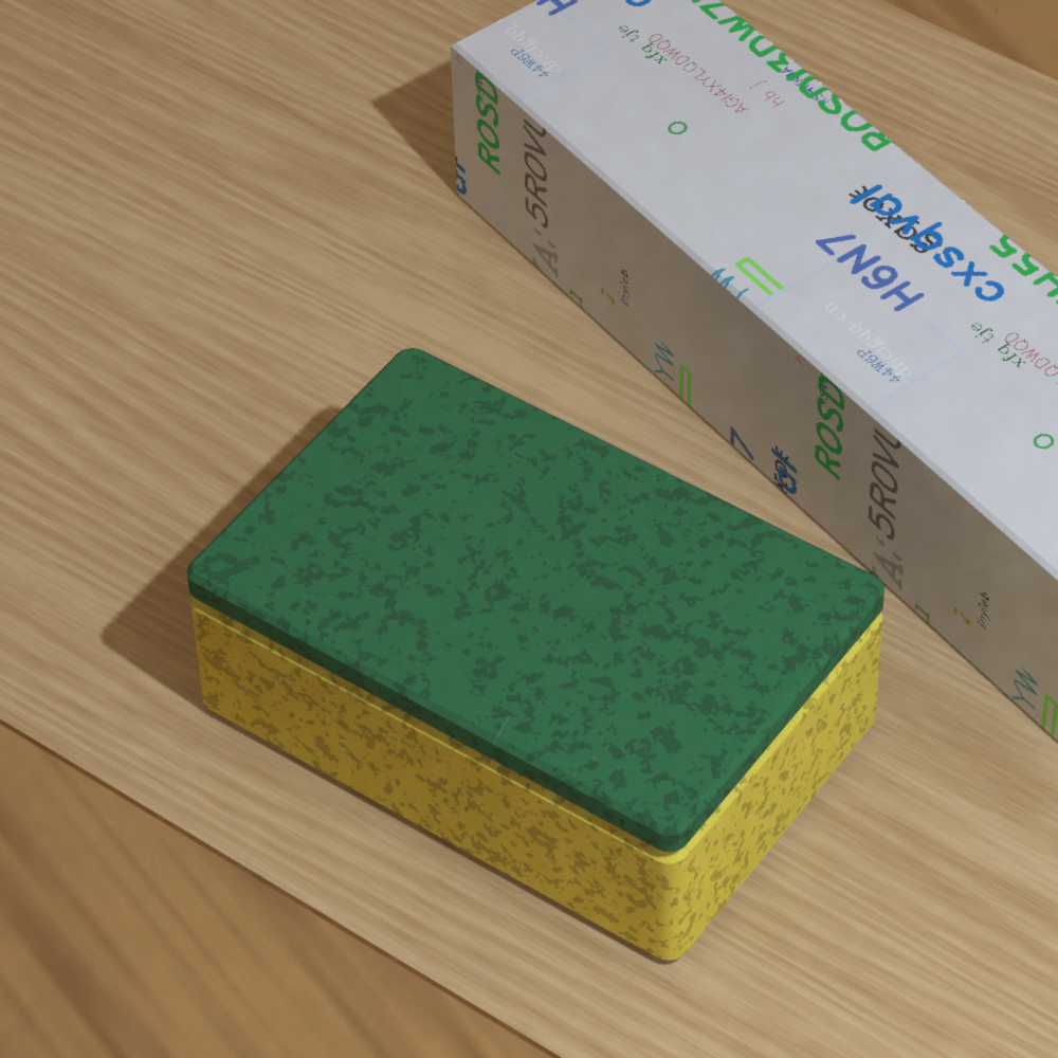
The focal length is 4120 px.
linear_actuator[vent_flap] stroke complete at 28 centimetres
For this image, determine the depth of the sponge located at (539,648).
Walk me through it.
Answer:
True size ≈ 6.9 cm
Edge pixels: (427, 830), (635, 456)
Size in the image = √((635 - 427)² + (830 - 456)²) = 428 px
Distance = focal length × true size / size in the image = 4120 × 6.9 / 428 = 66.4 cm
